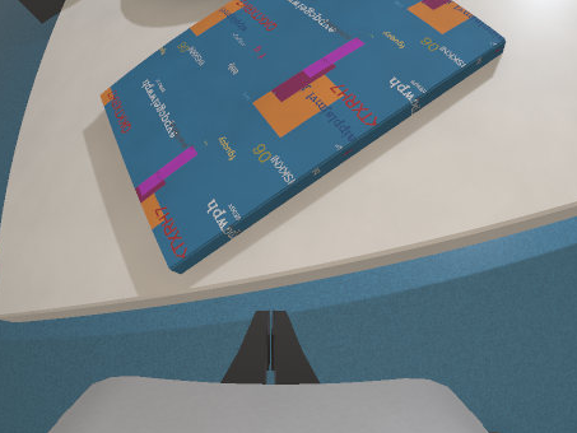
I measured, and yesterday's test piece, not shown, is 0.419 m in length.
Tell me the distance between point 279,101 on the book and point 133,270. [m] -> 0.135 m
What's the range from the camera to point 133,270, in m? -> 0.21 m
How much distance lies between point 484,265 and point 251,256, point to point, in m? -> 0.979 m
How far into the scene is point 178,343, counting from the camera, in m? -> 1.111 m
